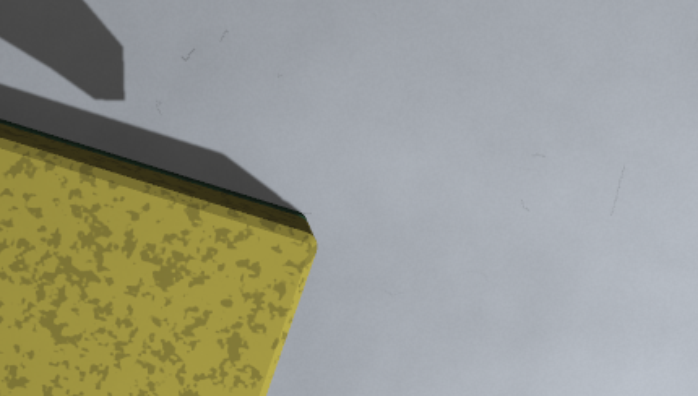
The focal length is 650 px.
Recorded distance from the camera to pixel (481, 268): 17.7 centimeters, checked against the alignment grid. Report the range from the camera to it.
17.7 centimeters
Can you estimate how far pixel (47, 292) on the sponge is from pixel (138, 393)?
3.1 centimeters
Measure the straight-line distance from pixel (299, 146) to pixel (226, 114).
2 centimeters
